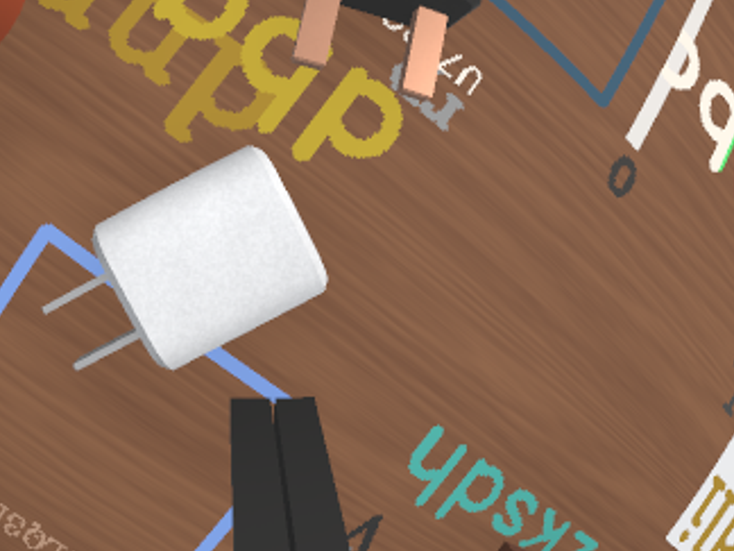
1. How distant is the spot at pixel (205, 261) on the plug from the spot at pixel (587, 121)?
10 centimeters
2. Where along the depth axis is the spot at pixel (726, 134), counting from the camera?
15.7 centimeters
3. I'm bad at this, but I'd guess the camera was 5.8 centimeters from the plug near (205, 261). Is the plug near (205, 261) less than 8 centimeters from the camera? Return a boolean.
false
